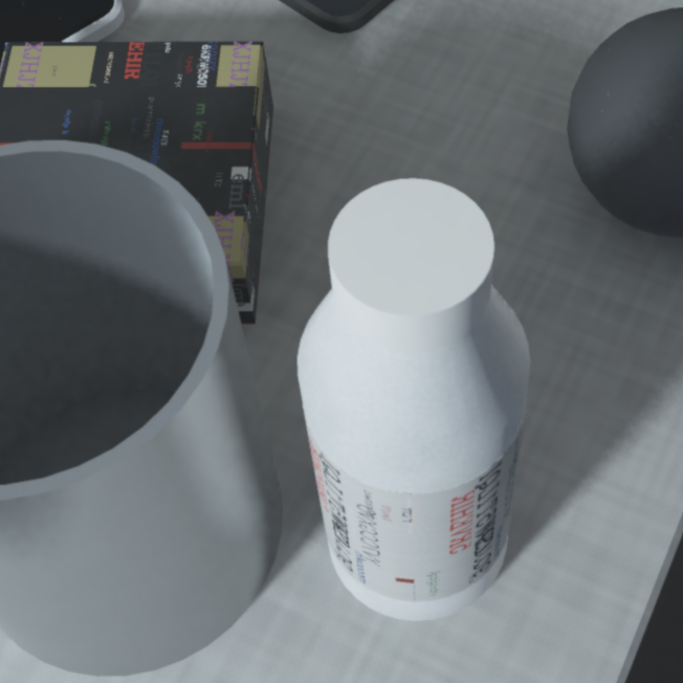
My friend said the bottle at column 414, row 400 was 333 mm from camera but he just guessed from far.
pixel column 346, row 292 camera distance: 231 mm
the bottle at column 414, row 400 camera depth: 248 mm
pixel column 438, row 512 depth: 279 mm
